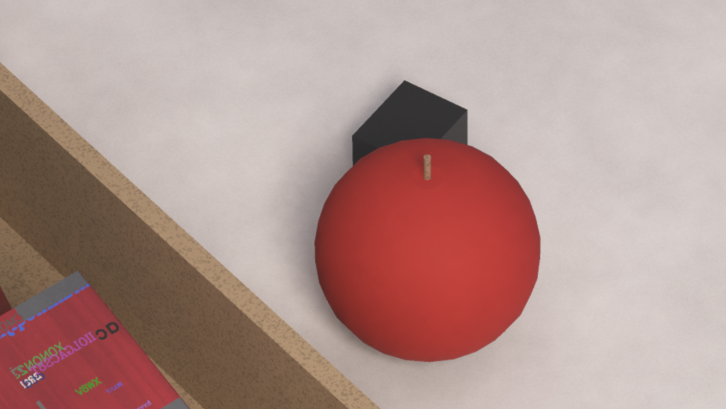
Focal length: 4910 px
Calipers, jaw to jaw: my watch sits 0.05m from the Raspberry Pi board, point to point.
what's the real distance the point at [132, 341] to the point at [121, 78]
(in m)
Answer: Roughly 0.25m.
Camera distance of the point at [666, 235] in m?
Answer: Somewhere near 1.79m.
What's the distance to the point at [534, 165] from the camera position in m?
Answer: 1.82m or so.
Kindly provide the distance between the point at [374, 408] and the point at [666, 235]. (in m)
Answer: Around 0.2m, point to point.
